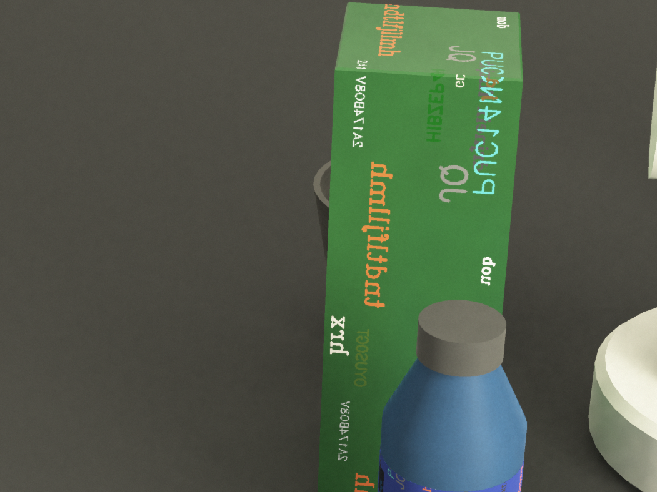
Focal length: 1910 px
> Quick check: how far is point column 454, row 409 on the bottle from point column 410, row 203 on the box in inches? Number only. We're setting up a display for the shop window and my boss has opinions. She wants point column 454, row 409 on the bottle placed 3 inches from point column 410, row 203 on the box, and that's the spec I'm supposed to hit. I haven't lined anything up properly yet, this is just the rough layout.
3.7
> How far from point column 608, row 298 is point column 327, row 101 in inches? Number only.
10.7
